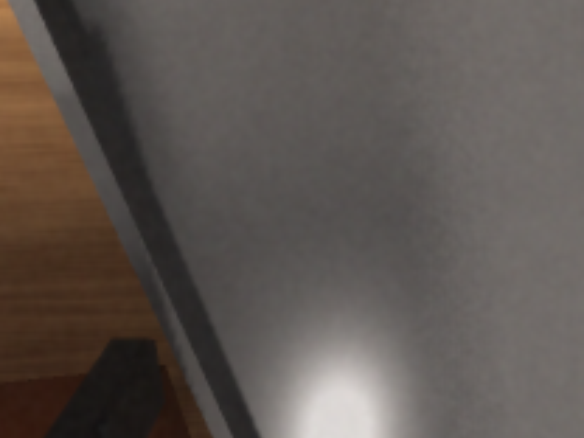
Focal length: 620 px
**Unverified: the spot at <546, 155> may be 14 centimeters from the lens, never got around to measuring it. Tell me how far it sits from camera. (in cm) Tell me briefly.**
Roughly 14.8 centimeters.

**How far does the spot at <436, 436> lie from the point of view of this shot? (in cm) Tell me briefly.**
Looks like 19.5 centimeters.

